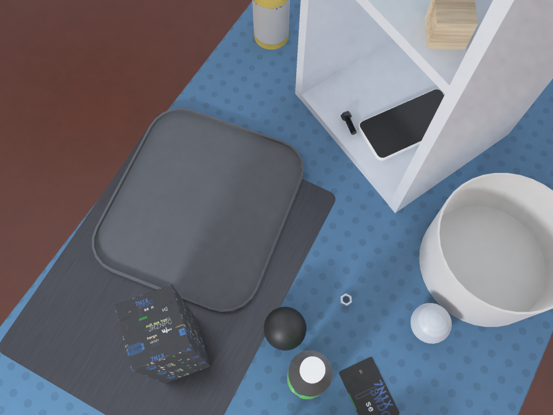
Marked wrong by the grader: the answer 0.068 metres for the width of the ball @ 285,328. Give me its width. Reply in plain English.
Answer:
Width-wise, the ball @ 285,328 comes in at 0.059 metres.
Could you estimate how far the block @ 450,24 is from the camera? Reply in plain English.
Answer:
Seen from the camera, the block @ 450,24 lies at a depth of 0.563 metres.
